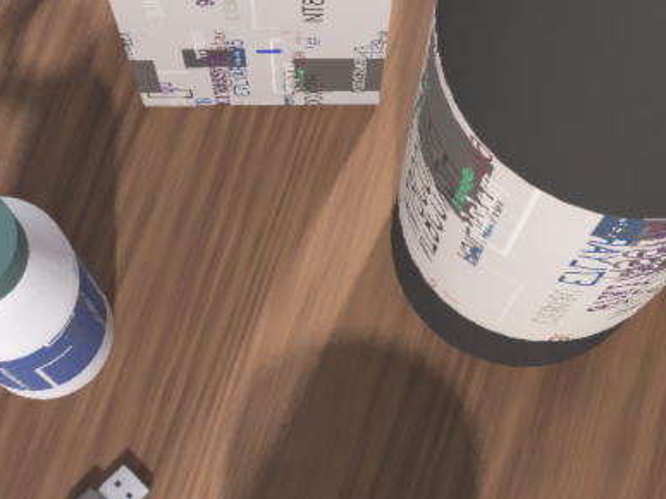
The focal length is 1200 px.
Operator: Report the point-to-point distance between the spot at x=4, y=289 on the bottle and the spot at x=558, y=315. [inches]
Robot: roughly 5.8 inches
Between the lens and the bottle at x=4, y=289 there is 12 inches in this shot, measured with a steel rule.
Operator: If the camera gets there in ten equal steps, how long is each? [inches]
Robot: 1.2 inches
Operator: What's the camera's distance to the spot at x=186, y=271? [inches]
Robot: roughly 16 inches
